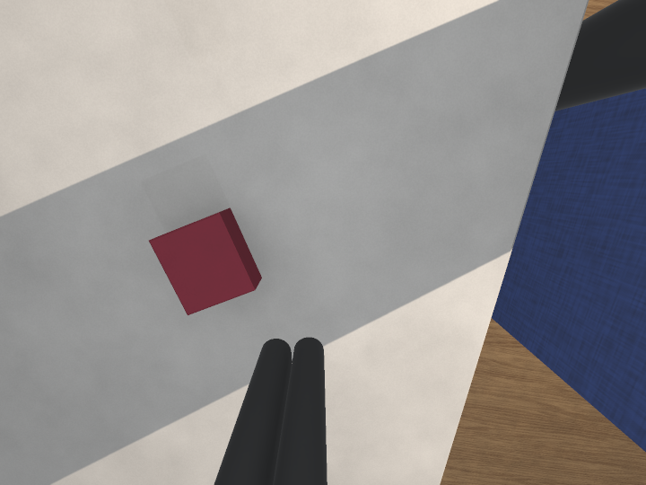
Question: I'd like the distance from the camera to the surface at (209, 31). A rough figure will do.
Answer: I'd estimate 14 cm.

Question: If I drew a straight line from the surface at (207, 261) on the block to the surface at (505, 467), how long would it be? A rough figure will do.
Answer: That's roughly 151 cm.

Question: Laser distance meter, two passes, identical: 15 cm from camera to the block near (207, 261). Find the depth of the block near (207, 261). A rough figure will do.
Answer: The stated value is 15 cm.

